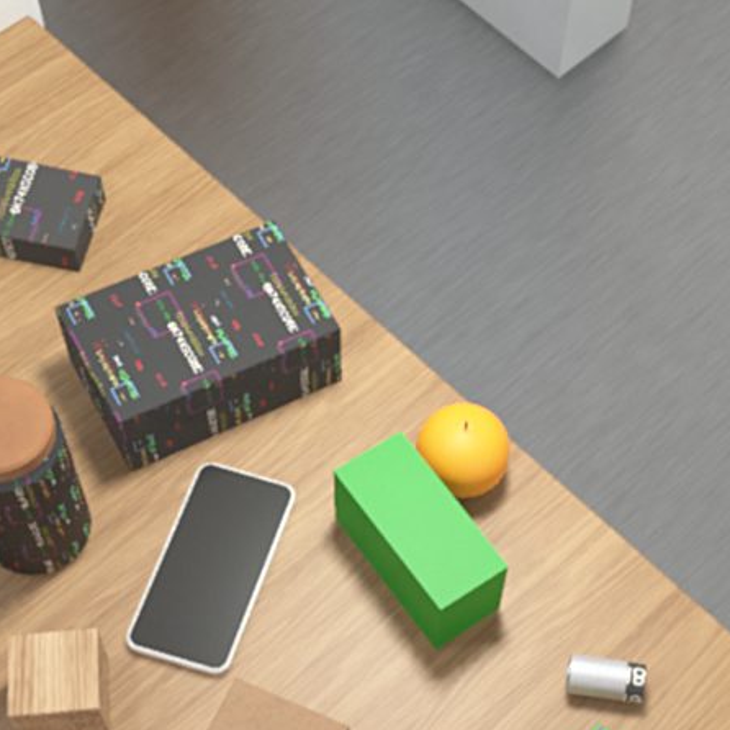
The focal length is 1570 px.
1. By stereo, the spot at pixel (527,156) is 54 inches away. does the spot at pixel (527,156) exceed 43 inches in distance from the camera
Yes.
